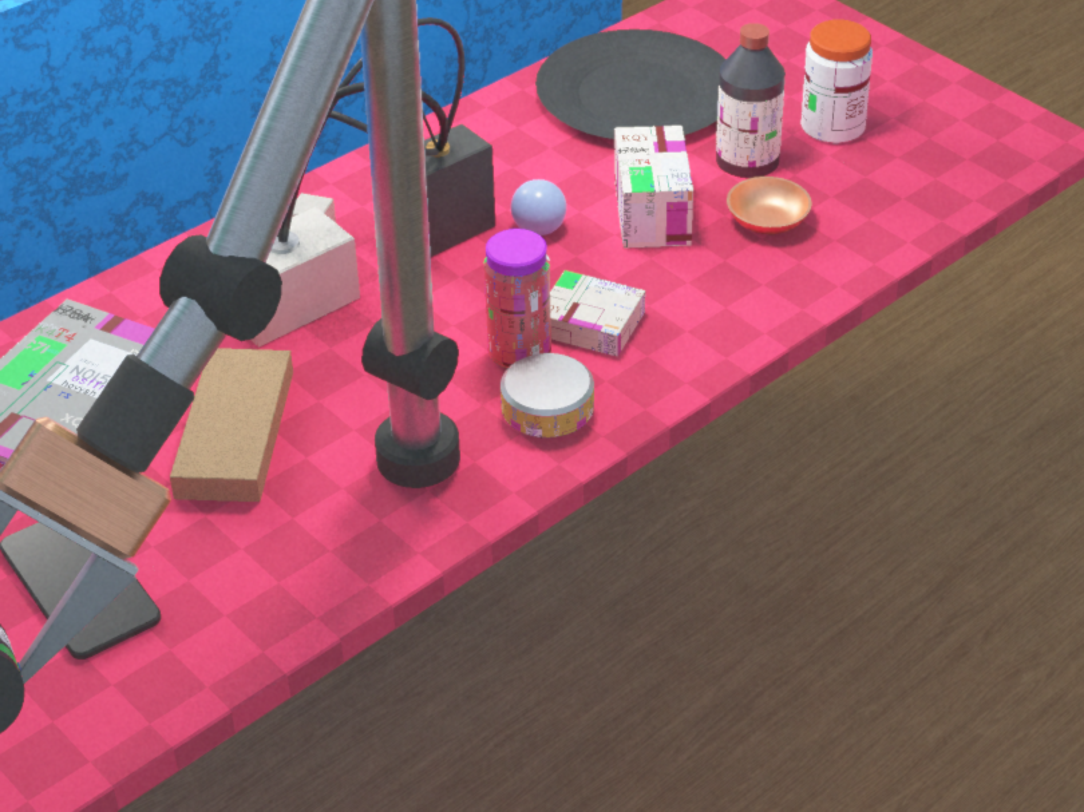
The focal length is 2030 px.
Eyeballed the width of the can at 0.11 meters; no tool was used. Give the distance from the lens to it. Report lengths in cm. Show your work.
Physical size ≈ 8.3 cm
Edge pixels: (501, 395), (593, 395)
Size in the image = 593 - 501 = 92 px
Depth = focal length × physical size / size in the image = 2030 × 8.3 / 92 = 183.1 cm
